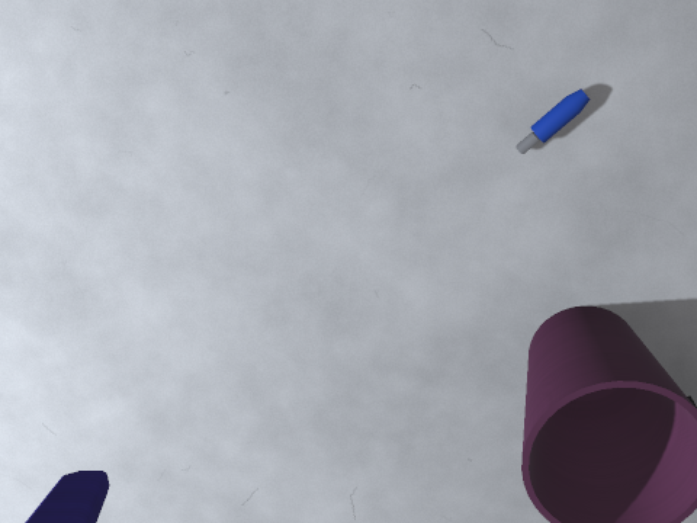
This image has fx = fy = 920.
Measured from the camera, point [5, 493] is 21 inches away.
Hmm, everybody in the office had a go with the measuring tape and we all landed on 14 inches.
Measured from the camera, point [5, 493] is 14 inches away.
